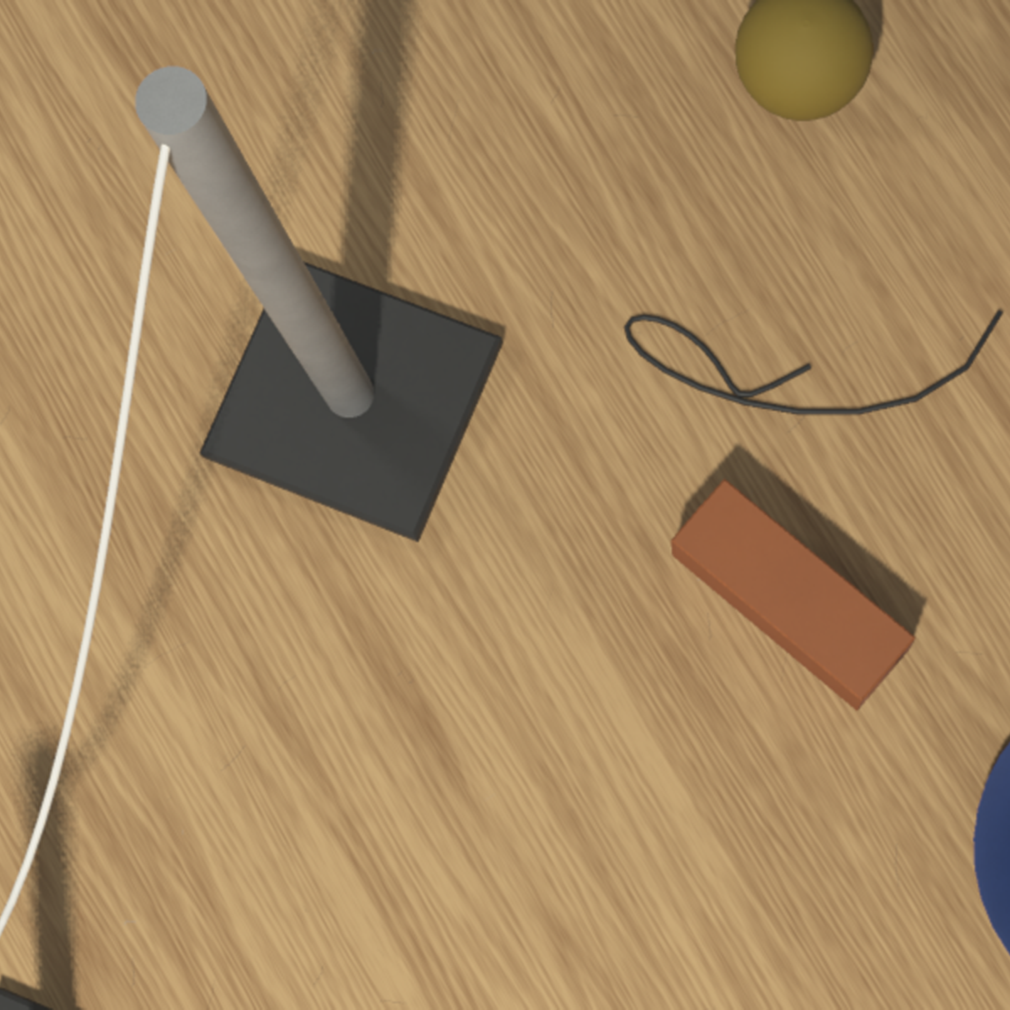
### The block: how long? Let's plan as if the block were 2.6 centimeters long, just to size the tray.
11.4 centimeters

